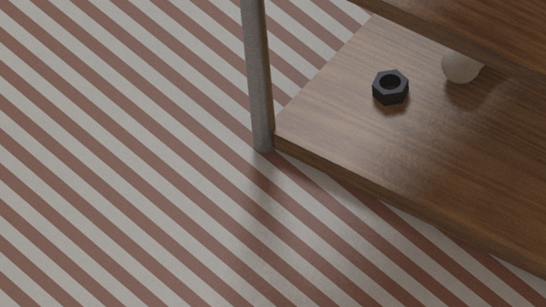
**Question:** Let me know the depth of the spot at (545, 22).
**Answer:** 1.84 metres

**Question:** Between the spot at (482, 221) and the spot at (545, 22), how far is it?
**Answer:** 0.14 metres

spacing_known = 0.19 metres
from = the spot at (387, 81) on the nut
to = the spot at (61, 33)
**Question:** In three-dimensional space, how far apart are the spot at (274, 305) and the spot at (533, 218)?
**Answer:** 0.14 metres

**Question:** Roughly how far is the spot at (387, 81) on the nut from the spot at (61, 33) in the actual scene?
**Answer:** 0.19 metres

